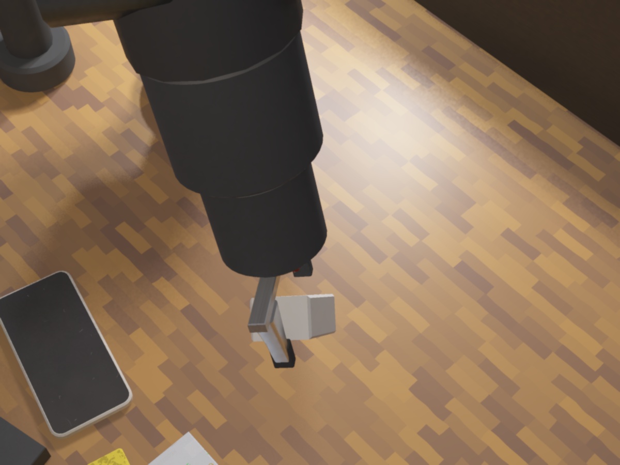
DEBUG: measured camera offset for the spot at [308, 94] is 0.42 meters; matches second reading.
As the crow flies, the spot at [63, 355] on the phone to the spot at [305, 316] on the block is 0.375 meters.
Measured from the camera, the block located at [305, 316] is 0.486 meters away.
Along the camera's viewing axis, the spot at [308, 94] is 0.42 meters out.
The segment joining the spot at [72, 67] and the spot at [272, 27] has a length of 0.642 meters.
